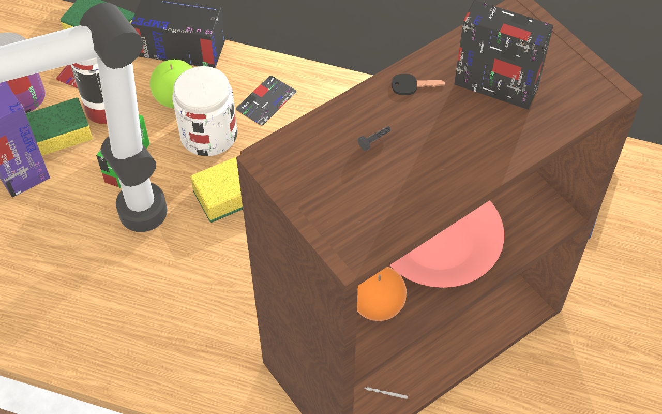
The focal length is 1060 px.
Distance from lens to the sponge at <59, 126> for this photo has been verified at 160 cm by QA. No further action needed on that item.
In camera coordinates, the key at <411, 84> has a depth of 108 cm.
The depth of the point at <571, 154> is 122 cm.
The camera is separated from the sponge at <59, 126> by 160 cm.
